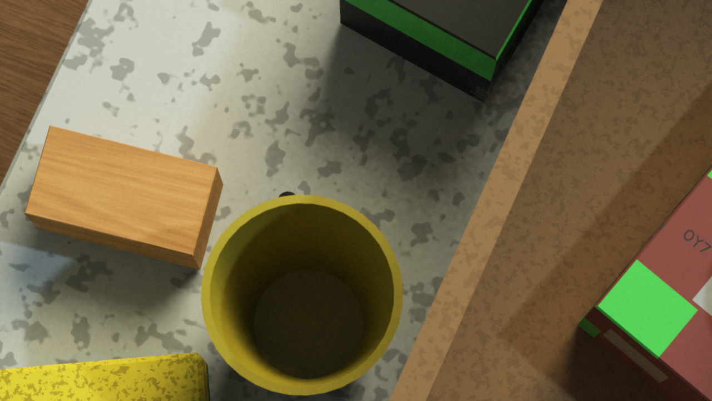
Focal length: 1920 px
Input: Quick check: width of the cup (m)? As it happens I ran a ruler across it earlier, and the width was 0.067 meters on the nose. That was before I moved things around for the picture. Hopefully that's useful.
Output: 0.067 meters
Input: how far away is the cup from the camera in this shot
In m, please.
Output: about 0.726 meters
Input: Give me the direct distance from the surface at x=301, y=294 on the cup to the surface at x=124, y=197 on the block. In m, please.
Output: about 0.078 meters
